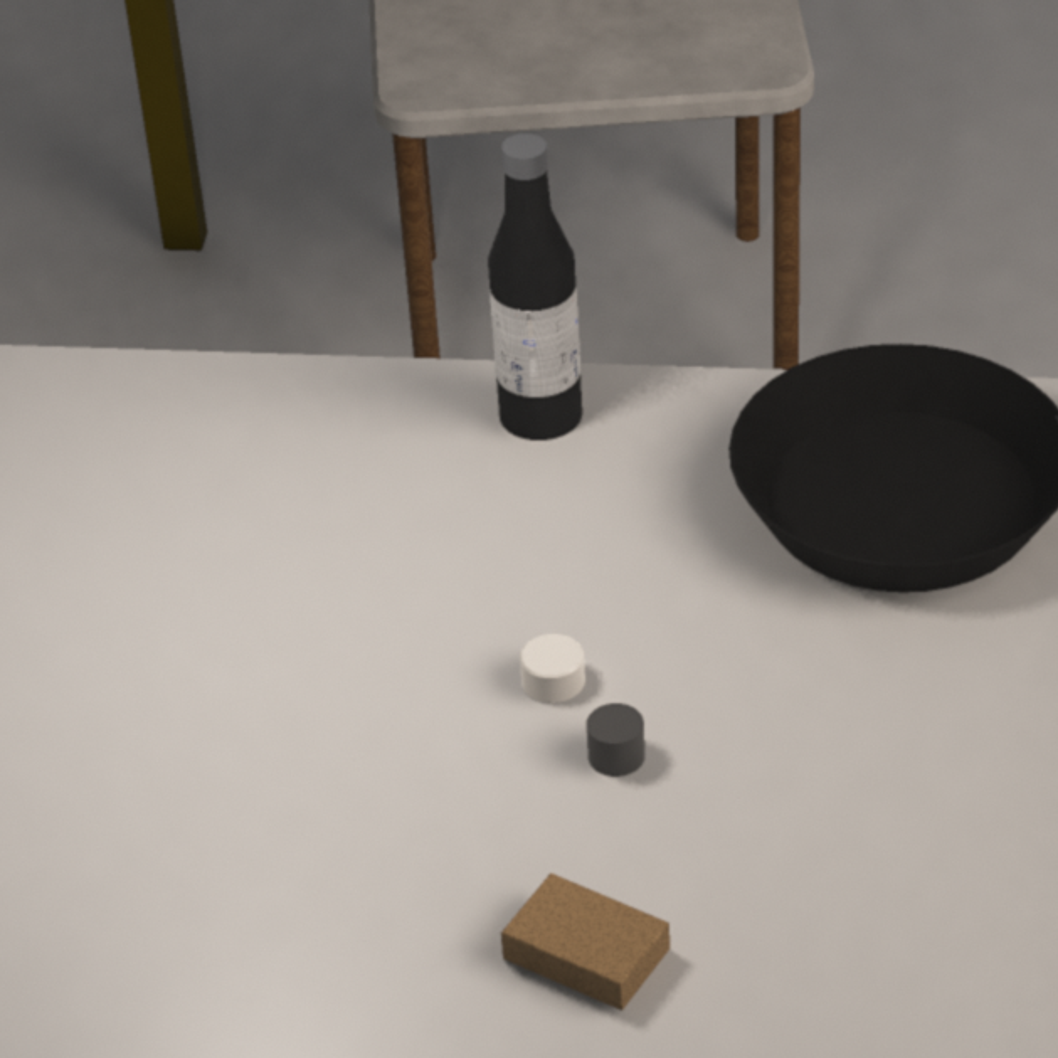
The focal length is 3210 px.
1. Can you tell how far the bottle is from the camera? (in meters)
Around 2.2 m
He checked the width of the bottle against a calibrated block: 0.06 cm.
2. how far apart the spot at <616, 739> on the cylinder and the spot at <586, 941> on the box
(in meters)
Around 0.17 m
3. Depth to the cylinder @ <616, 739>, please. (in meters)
Around 2.02 m
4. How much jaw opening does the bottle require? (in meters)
It looks closer to 0.06 m, so I'd double-check that 0.06 cm.
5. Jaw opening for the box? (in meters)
Around 0.06 m
